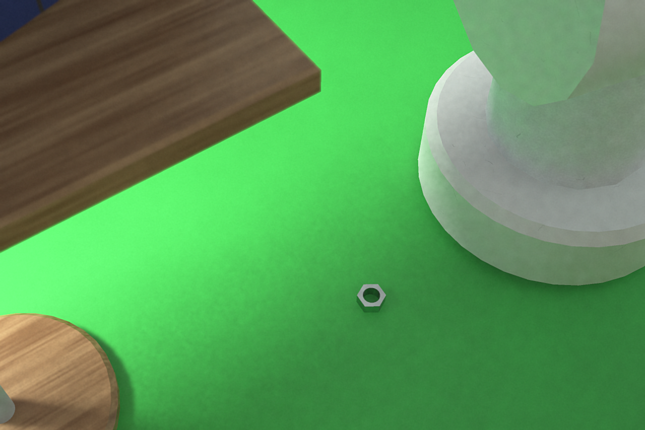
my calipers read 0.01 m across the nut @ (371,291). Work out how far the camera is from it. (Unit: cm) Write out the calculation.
Physical span ≈ 1.0 cm (given)
Edge pixels: (357, 298), (385, 298)
Span in the image = 385 - 357 = 28 px
Focal length ≈ 820 px
Distance = focal length × physical span / span in the image = 820 × 1.0 / 28 = 29.3 cm
